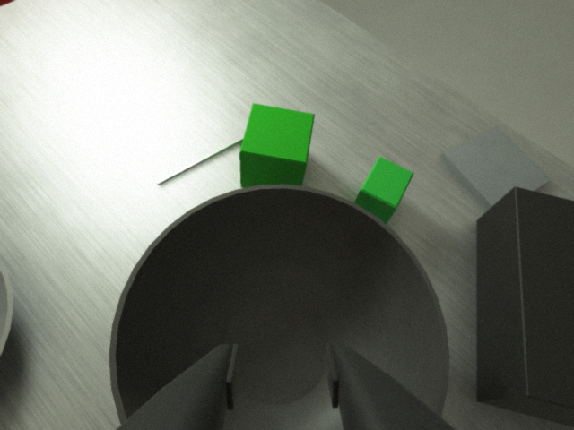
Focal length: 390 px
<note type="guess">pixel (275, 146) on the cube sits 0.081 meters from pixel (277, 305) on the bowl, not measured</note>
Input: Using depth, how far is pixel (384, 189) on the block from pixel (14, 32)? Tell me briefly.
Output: Around 0.379 meters.
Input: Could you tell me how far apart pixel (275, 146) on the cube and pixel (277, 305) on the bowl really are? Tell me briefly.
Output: Around 0.112 meters.
